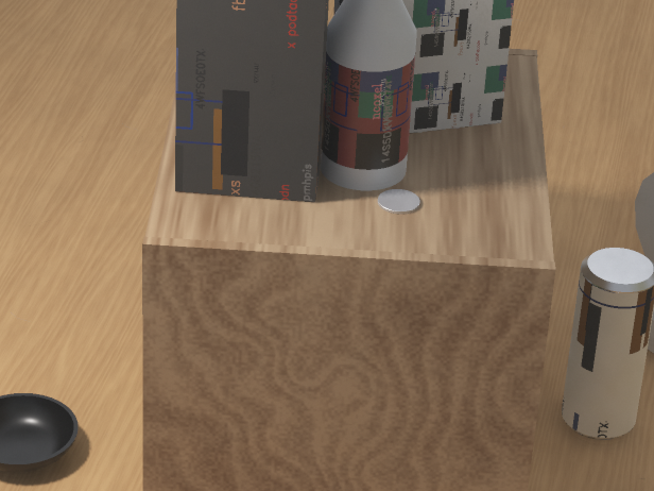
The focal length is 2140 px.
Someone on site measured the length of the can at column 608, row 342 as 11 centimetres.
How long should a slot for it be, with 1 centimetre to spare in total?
12 centimetres
